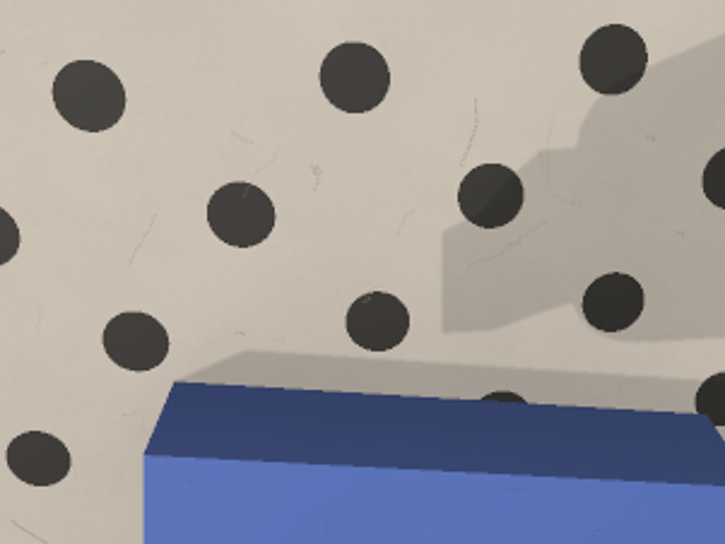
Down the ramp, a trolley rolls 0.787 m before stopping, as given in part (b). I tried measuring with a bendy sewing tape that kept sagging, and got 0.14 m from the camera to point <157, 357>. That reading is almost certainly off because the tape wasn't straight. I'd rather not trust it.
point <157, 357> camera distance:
0.212 m
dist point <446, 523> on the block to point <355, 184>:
0.066 m
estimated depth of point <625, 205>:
0.201 m
